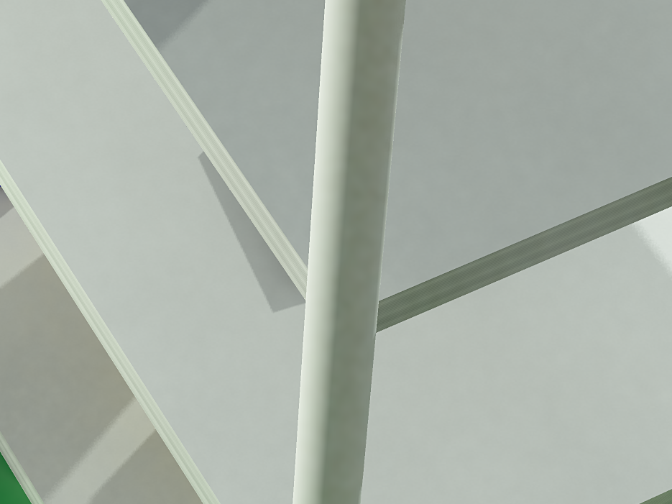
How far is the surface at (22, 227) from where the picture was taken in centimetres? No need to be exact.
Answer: 121 cm
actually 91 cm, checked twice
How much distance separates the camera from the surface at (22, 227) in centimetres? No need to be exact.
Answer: 91 cm
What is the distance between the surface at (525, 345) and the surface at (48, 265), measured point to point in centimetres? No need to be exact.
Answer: 18 cm
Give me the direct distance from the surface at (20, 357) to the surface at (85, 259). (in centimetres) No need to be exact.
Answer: 12 cm
